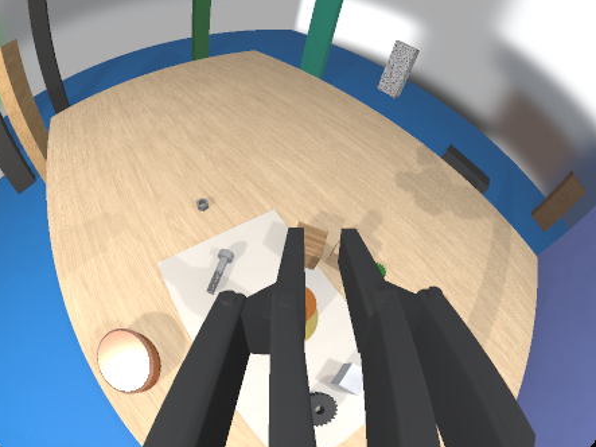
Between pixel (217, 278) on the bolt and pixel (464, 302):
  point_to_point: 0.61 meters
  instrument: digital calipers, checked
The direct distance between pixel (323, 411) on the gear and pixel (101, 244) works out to 0.556 meters.
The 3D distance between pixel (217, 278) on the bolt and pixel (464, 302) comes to 0.61 meters.
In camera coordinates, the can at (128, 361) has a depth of 0.262 meters.
